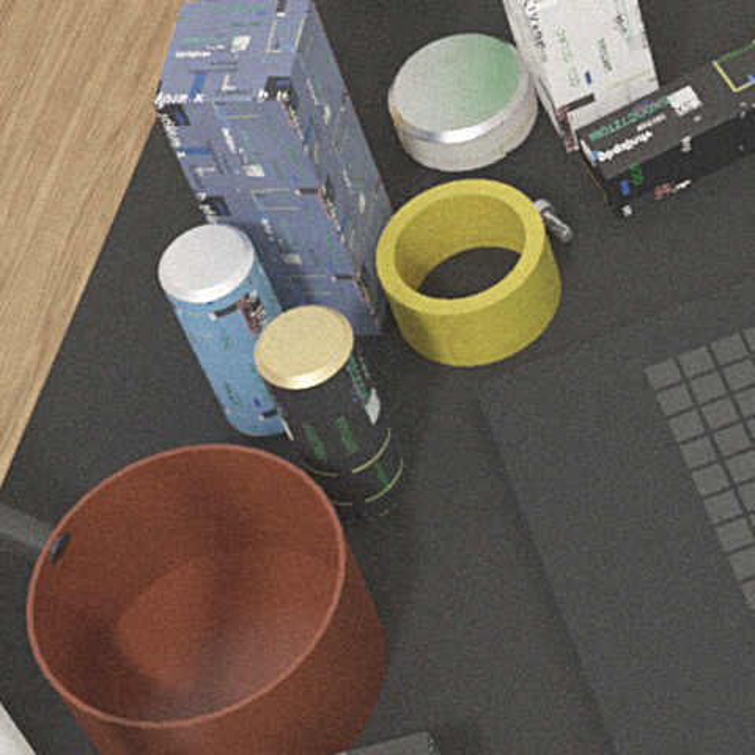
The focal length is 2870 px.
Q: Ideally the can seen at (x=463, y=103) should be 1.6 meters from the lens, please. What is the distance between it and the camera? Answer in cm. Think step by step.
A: True size ≈ 8.4 cm
Endpoints: (395, 125), (530, 80)
Apparent size = √((530 − 395)² + (125 − 80)²) = 142 px
Depth = focal length × true size ÷ apparent size = 2870 × 8.4 ÷ 142 = 169.8 cm
